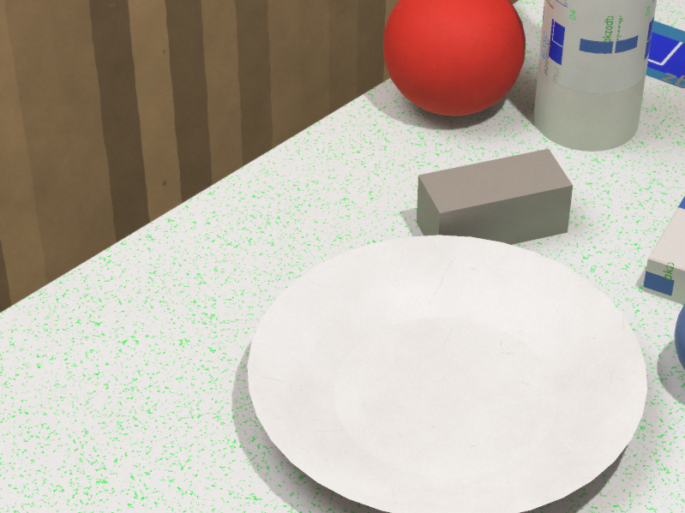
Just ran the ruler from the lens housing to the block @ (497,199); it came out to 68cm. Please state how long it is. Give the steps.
Distance from the camera ≈ 68.0 cm (given)
Edge pixels: (417, 219), (572, 187)
Size in the image = √((572 - 417)² + (219 - 187)²) = 158 px
Focal length ≈ 1720 px
Actual size = distance from the camera × size in the image / focal length = 68.0 × 158 / 1720 = 6.2 cm
